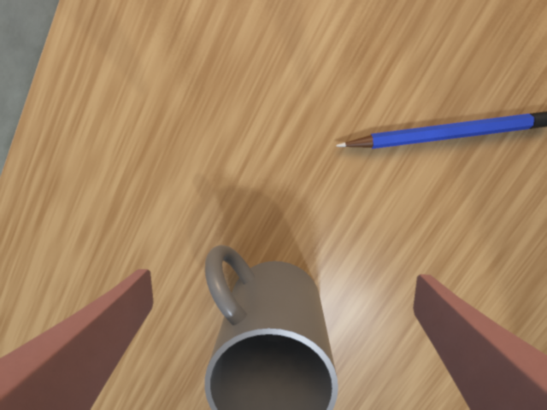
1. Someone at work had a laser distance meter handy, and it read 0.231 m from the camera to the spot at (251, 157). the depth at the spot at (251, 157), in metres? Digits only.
0.231
